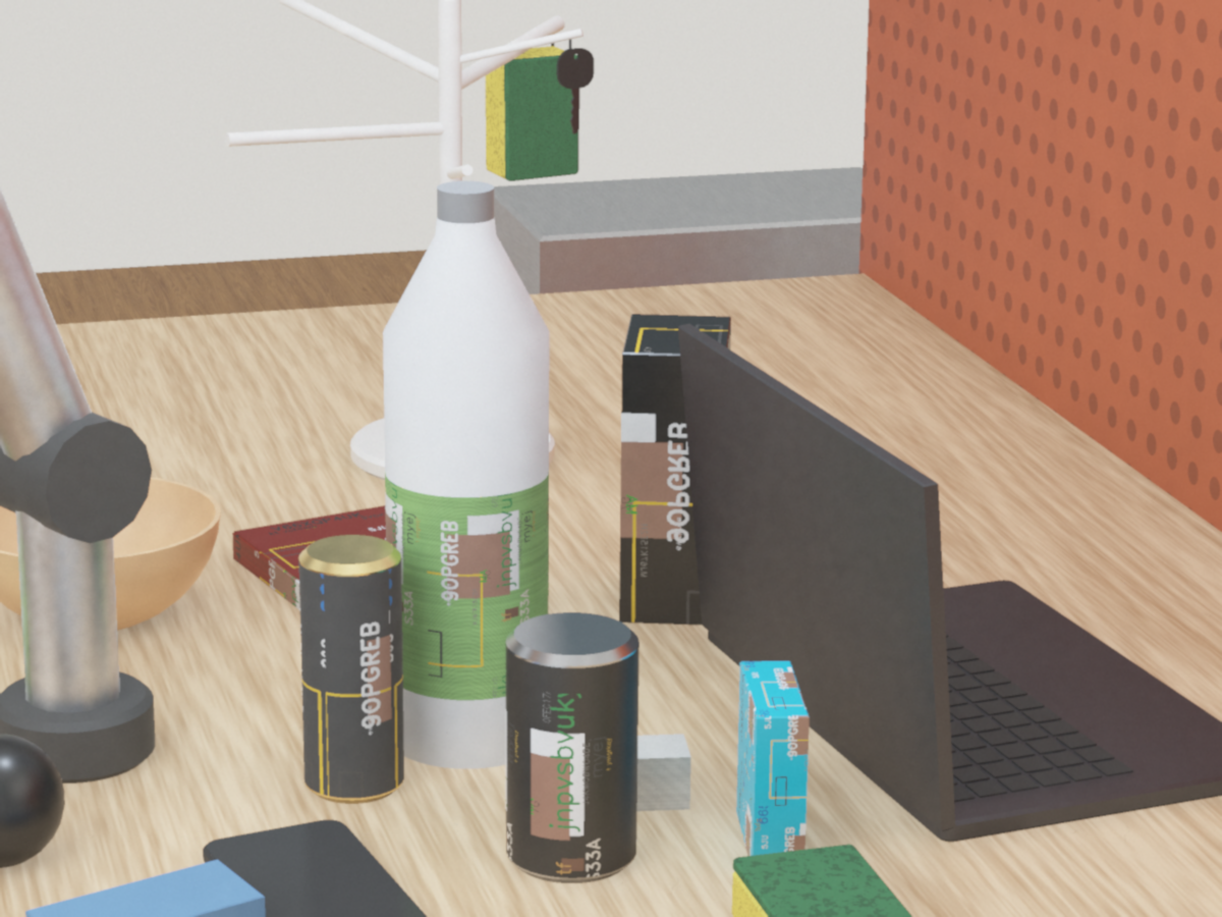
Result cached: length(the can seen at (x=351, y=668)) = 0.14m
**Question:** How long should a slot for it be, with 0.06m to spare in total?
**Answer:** 0.2m.

